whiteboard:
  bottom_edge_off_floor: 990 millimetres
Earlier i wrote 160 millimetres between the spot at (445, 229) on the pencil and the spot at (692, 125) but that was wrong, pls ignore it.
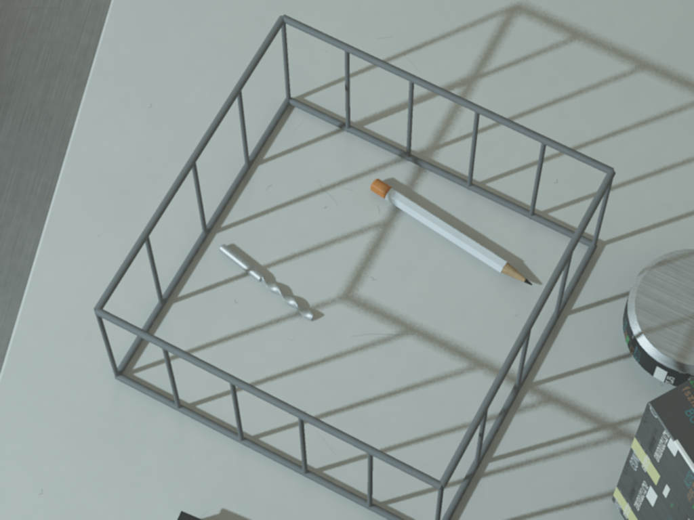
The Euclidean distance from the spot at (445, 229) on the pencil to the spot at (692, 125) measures 186 millimetres.
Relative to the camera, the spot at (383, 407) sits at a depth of 1309 millimetres.
